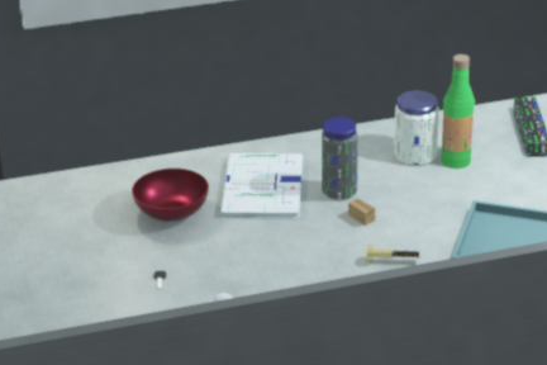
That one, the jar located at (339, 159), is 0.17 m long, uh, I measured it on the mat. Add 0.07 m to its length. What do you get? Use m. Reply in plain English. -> It works out to 0.24 m.
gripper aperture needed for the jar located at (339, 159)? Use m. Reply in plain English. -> 0.07 m
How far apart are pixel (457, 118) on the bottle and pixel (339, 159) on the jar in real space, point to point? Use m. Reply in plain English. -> 0.28 m
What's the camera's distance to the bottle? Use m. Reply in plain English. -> It's 3.09 m away.
